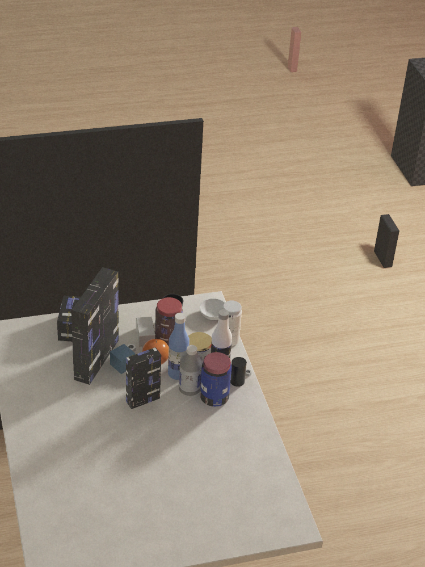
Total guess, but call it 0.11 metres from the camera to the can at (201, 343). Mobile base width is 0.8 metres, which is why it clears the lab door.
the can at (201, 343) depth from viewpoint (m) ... 3.44
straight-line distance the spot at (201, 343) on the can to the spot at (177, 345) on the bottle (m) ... 0.18
